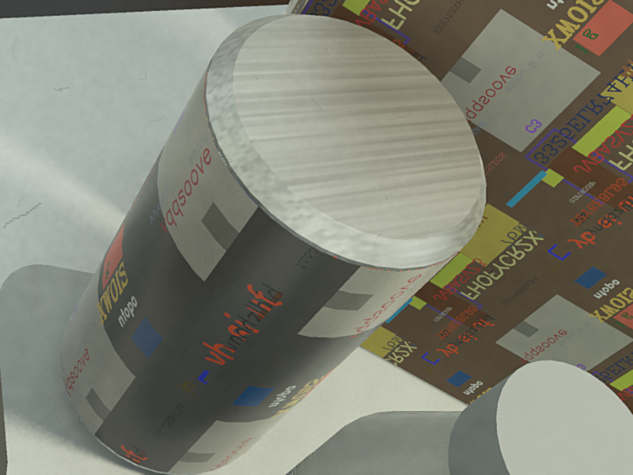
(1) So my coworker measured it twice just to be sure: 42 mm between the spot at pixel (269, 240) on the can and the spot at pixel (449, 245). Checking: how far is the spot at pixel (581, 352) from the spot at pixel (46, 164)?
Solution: approximately 204 mm
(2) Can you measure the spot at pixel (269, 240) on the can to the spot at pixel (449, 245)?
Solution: 42 mm
